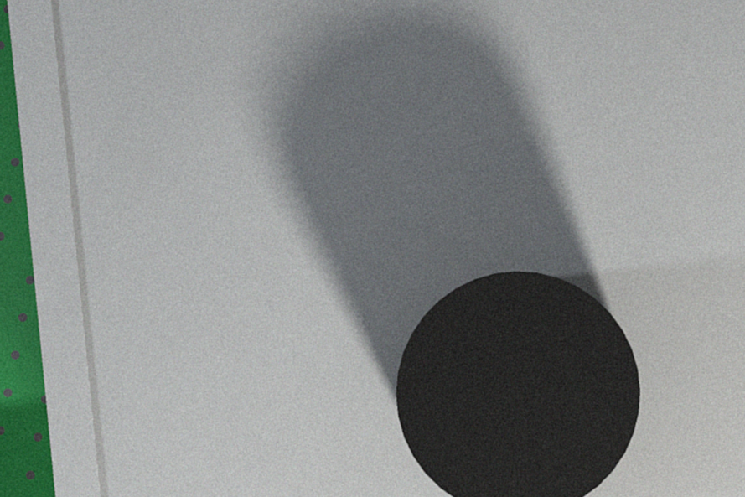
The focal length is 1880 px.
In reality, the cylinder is 4.6 centimeters wide.
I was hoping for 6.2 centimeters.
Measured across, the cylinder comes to 4.6 centimeters.
